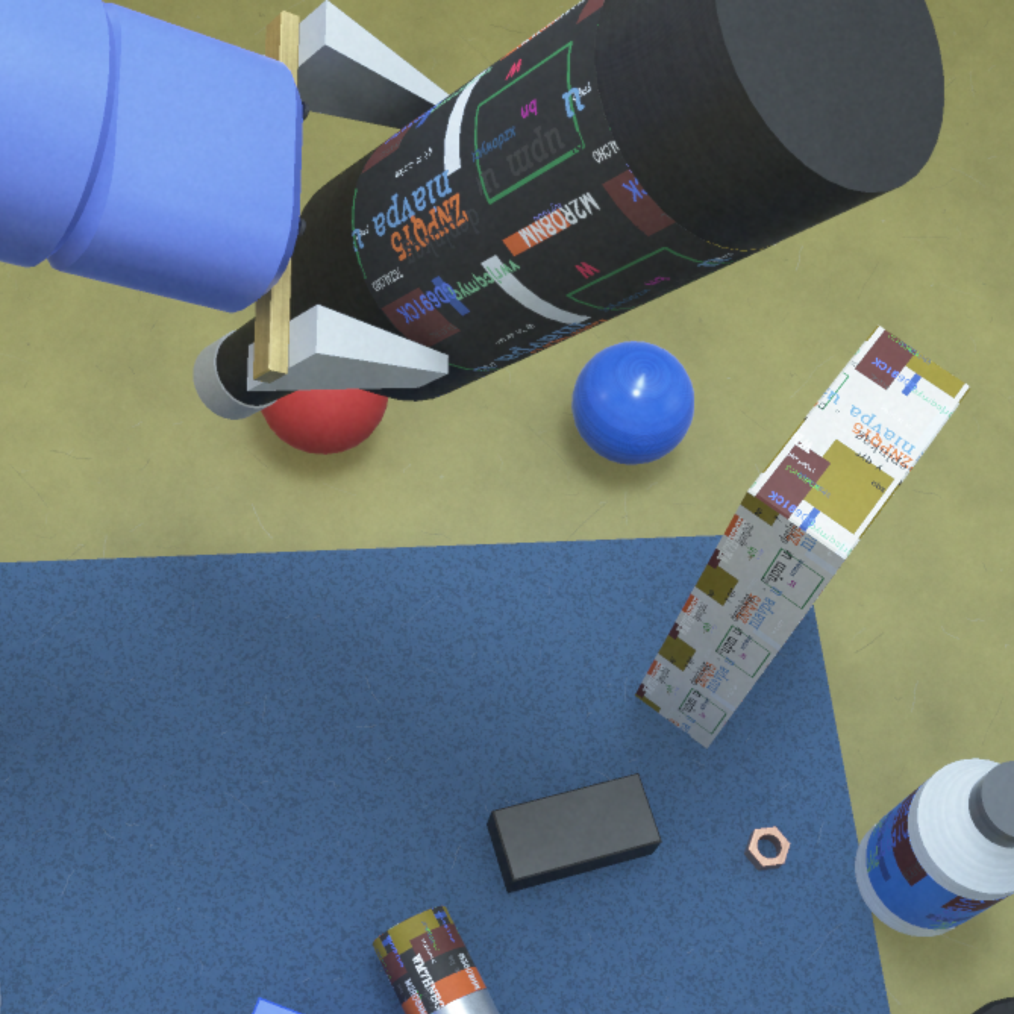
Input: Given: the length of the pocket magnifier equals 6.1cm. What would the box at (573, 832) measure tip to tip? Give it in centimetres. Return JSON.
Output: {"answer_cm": 7}
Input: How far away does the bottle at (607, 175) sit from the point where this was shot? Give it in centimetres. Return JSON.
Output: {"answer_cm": 39}
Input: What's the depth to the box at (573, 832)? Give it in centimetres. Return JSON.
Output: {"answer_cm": 68}
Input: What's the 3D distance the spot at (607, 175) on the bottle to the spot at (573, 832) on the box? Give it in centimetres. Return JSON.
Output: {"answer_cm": 35}
